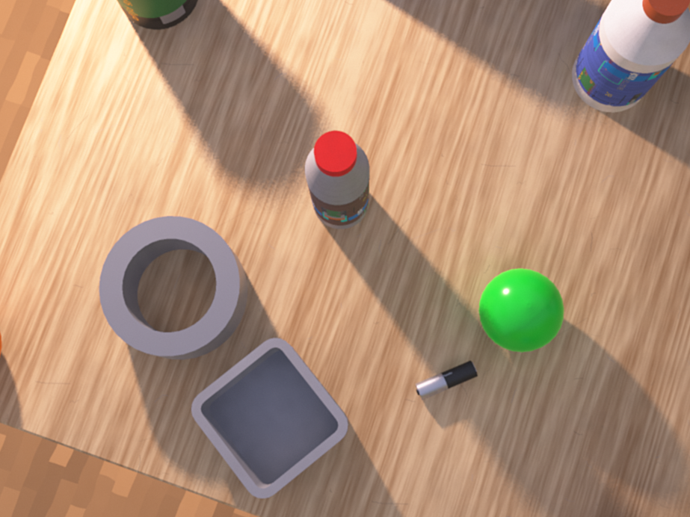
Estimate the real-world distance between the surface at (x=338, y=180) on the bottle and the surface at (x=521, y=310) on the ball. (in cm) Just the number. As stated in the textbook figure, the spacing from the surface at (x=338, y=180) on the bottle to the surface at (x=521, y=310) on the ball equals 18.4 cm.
18.4
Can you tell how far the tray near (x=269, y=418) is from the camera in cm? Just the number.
76.2
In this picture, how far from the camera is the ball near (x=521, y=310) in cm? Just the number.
70.7
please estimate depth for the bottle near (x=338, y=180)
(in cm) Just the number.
66
